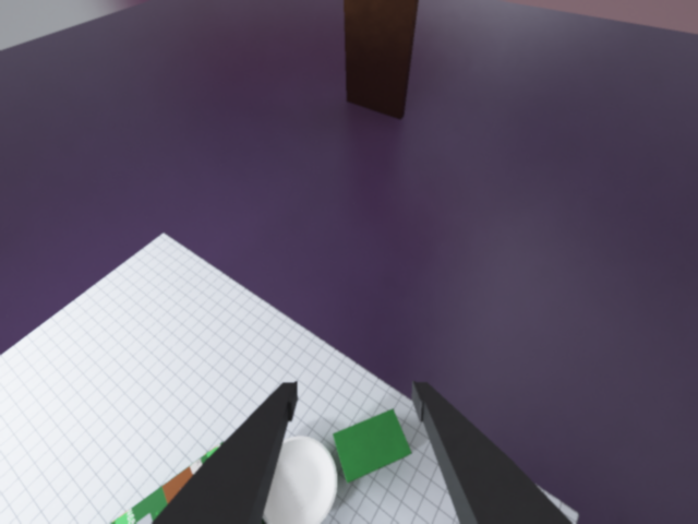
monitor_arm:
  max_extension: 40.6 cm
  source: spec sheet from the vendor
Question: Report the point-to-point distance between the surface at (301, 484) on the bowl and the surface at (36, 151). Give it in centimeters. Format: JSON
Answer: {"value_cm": 269.4}

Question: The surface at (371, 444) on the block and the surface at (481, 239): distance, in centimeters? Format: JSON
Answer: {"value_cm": 134.1}

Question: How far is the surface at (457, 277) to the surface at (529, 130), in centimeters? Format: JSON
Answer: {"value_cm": 129.7}

